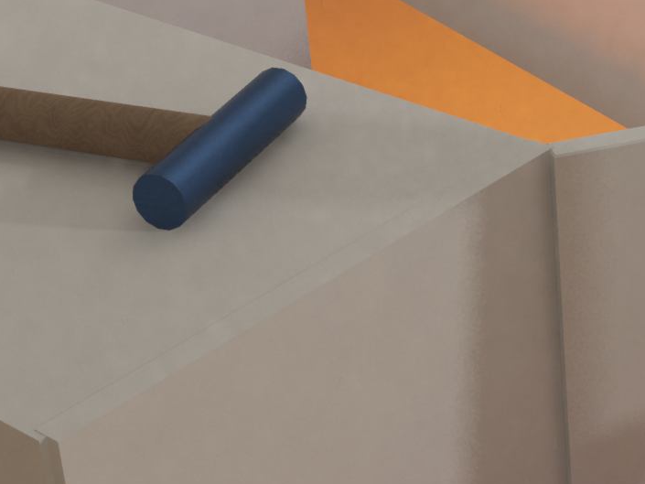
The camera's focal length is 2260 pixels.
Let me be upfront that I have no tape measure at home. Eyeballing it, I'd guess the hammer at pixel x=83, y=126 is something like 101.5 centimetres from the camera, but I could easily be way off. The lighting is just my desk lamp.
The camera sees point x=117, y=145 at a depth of 101.2 centimetres.
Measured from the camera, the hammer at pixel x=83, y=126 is 101.7 centimetres away.
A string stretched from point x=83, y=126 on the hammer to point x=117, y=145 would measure 1.9 centimetres.
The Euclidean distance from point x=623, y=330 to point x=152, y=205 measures 23.1 centimetres.
